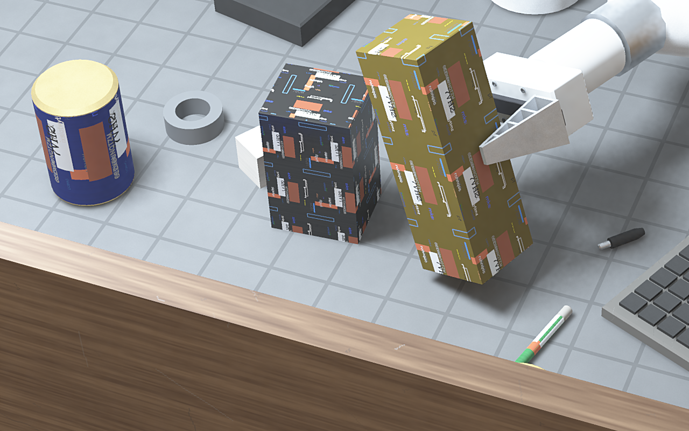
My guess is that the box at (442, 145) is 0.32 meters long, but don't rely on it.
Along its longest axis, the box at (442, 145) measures 0.22 meters.
